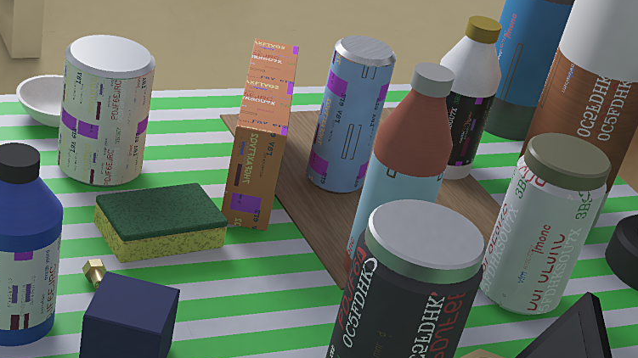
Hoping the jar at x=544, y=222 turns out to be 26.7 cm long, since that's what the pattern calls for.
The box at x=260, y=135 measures 4 cm across.
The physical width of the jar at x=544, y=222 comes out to 6.8 cm.
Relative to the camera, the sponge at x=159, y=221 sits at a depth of 88.9 cm.
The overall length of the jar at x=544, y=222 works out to 14.5 cm.
